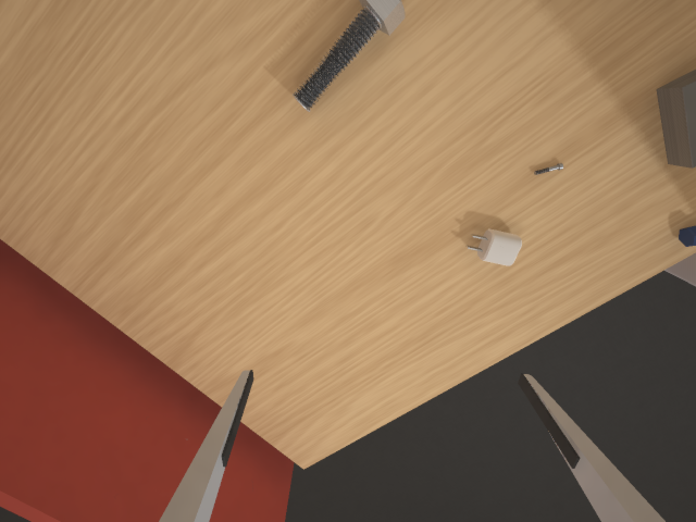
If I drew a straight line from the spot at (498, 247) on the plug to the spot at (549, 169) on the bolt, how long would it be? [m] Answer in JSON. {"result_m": 0.08}
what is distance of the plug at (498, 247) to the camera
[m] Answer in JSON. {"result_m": 0.33}
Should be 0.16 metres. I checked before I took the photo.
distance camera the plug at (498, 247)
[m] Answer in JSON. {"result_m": 0.16}
